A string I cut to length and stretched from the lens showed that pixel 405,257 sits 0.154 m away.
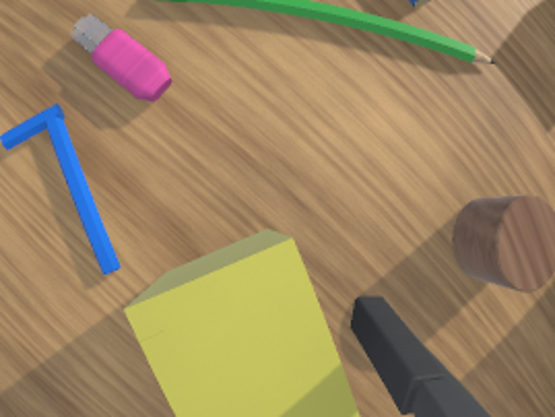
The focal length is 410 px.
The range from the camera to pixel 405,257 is 0.154 m.
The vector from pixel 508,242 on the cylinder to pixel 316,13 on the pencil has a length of 0.106 m.
